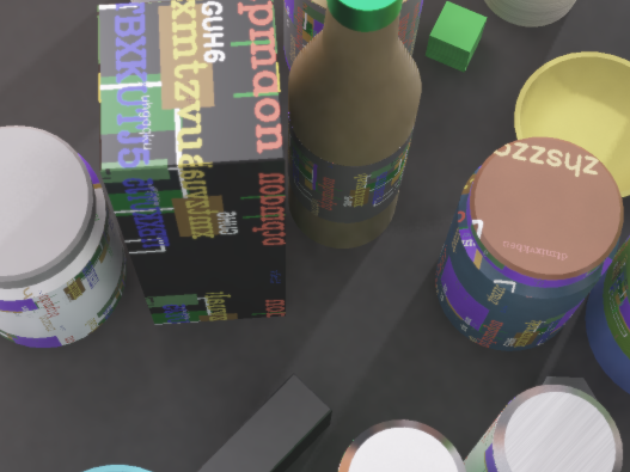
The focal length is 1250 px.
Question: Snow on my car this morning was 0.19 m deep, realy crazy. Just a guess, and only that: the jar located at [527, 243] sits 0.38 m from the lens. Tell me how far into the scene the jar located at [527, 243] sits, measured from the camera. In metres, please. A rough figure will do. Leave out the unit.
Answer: 0.56

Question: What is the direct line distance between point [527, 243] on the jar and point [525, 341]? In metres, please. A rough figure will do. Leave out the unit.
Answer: 0.1

